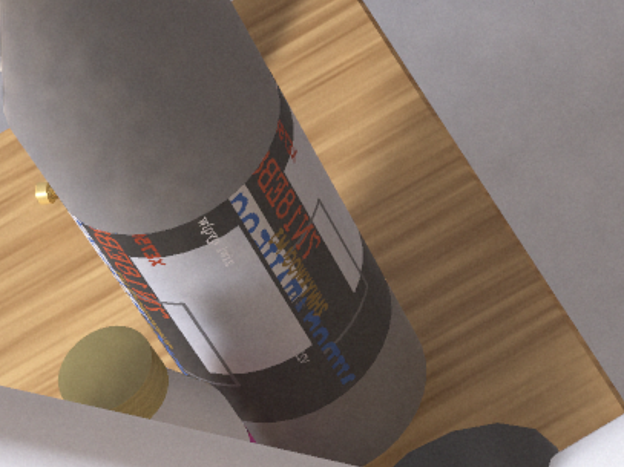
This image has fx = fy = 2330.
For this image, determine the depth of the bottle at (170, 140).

668 mm

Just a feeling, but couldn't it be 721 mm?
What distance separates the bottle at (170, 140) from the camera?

668 mm

